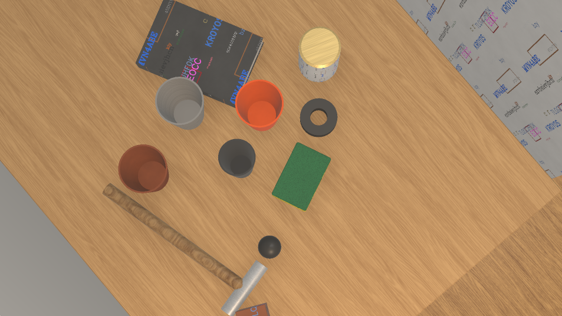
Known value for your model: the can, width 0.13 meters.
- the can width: 0.13 meters
